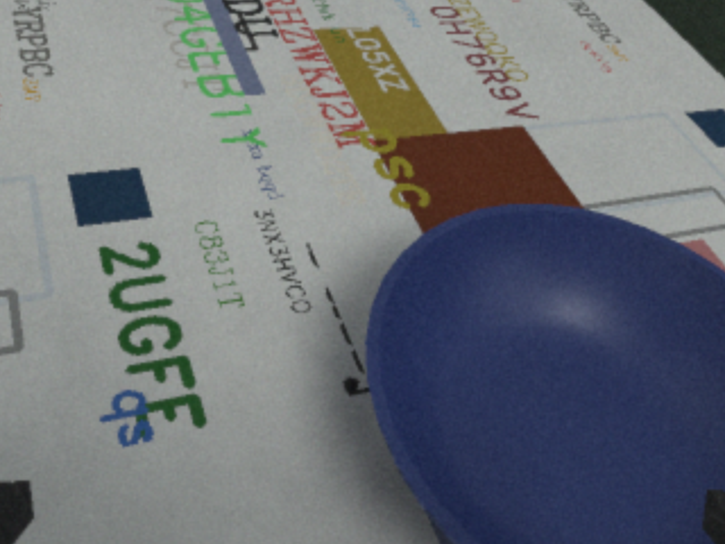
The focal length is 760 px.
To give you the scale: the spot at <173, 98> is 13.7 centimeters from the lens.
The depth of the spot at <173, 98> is 13.7 centimeters.
